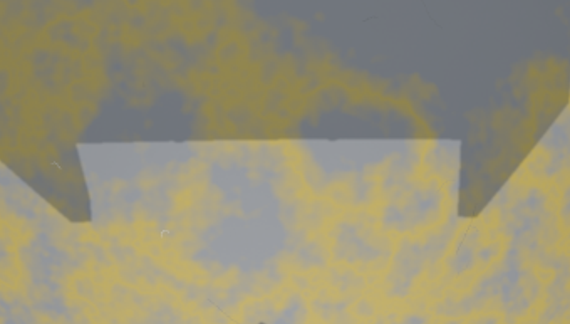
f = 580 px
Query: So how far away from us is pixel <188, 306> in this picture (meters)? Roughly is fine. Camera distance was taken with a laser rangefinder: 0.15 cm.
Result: Roughly 0.15 m. The 0.15 cm figure must have the wrong number or unit.
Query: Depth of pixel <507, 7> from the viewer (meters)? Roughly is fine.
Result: around 0.14 m
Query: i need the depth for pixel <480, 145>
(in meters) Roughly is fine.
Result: around 0.14 m
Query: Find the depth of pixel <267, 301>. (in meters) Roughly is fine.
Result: around 0.15 m
